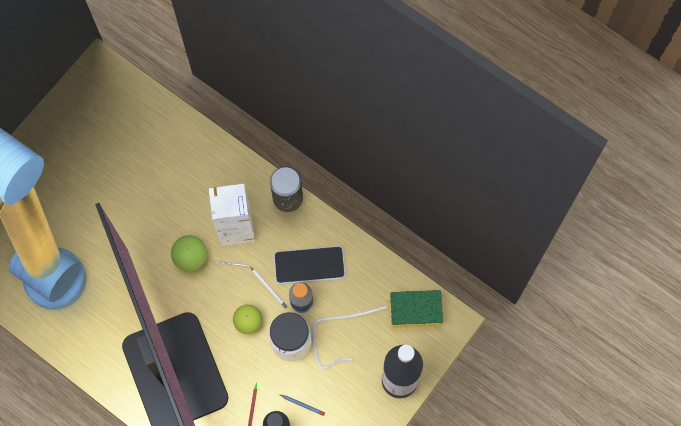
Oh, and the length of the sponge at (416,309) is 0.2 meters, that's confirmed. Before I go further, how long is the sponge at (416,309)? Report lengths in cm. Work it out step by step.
Actual size = 20.0 cm (from the question)
No estimate is needed, so the answer is 20.0 cm.
